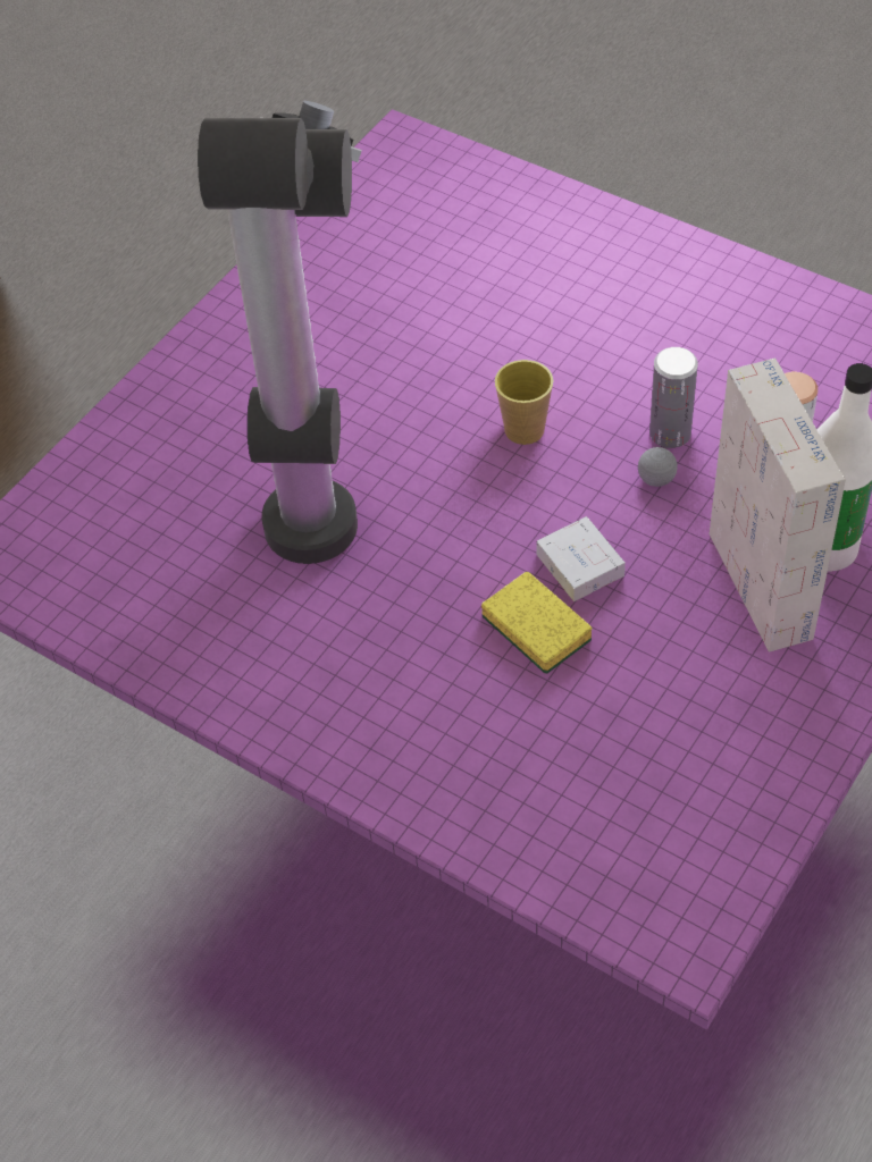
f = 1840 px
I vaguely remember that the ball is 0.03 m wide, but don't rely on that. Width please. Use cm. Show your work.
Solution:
Distance ≈ 225.3 cm
Opposite edges: (638, 466), (676, 466)
Span in pixels = 676 - 638 = 38 px
Real span = distance · span in pixels / focal length = 225.3 · 38 / 1840 = 4.7 cm
